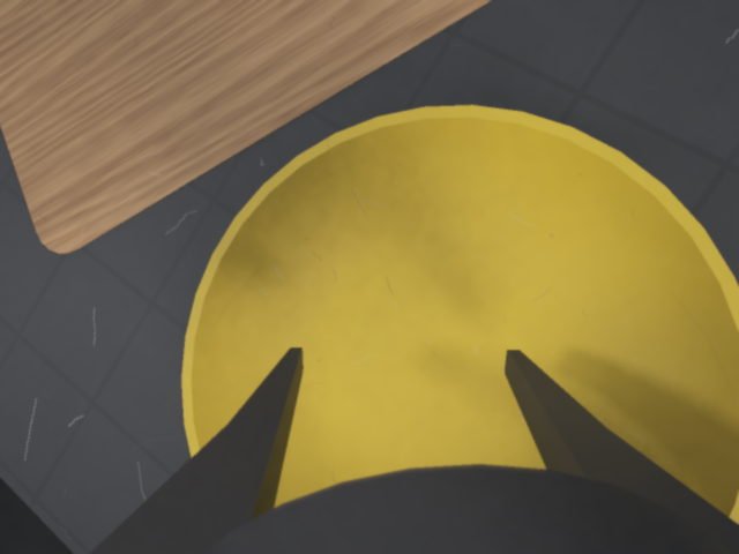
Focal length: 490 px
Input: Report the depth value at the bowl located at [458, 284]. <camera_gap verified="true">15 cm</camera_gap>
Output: 15 cm.
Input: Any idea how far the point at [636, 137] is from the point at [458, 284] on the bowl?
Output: 7 cm.
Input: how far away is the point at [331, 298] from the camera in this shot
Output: 16 cm.
